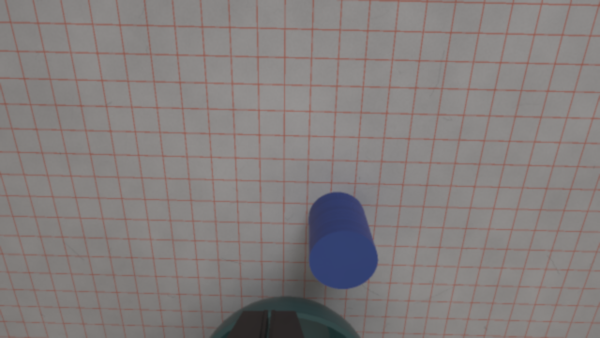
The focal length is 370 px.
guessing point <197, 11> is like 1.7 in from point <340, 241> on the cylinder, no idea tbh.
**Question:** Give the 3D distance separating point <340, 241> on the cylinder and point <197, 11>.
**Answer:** roughly 4.7 in

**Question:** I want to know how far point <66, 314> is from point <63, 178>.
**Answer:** roughly 3.6 in

